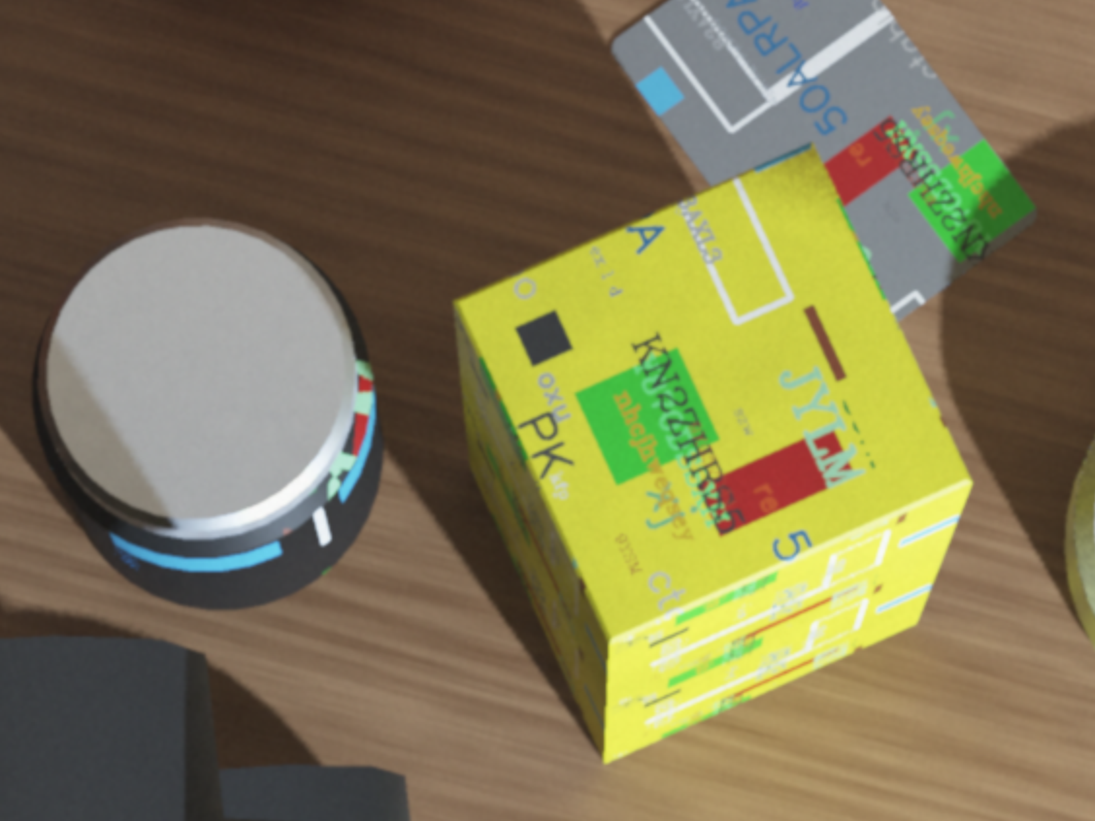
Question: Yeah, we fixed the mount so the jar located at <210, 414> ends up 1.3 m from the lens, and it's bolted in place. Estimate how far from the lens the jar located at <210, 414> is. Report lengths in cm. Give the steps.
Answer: Depth ≈ 130.0 cm (as stated)
No estimate is needed, so the answer is 130.0 cm.
